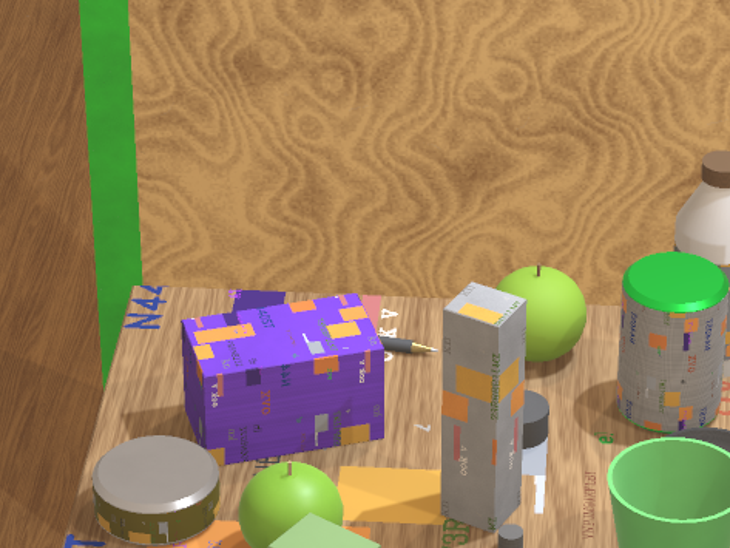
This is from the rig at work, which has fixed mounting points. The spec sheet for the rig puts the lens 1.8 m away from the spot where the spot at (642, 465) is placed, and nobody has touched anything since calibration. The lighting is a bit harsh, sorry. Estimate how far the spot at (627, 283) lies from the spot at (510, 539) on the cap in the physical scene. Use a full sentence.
A string stretched from the spot at (510, 539) on the cap to the spot at (627, 283) would measure 0.19 m.
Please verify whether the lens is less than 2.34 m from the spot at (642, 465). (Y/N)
Y
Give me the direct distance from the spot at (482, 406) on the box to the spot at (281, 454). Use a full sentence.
Taking depth into account, the spot at (482, 406) on the box and the spot at (281, 454) are 0.17 m apart.
